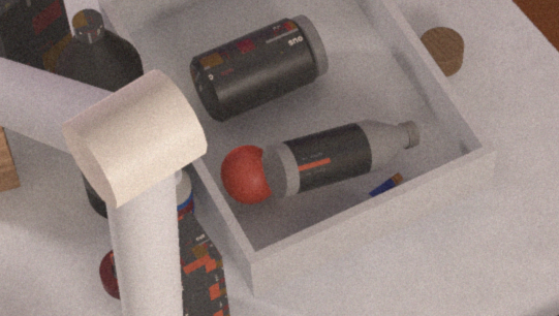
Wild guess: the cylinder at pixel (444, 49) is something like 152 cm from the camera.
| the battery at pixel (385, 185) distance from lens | 176 cm. |
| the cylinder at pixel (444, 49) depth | 184 cm. |
